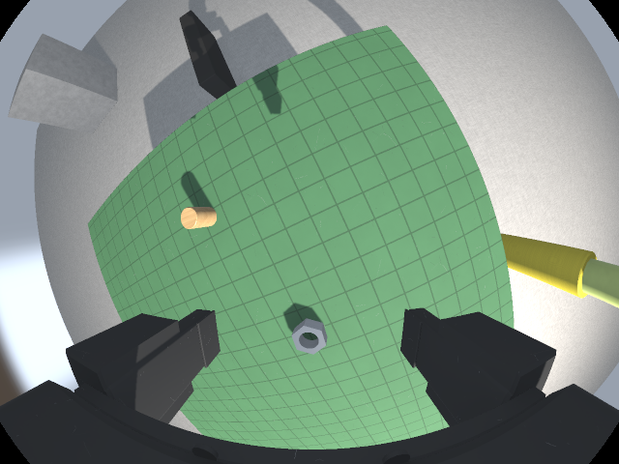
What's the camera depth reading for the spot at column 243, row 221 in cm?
Approximately 27.4 centimetres.
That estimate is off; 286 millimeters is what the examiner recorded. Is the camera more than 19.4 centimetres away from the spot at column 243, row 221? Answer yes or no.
Yes.
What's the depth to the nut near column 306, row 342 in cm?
Approximately 28 centimetres.
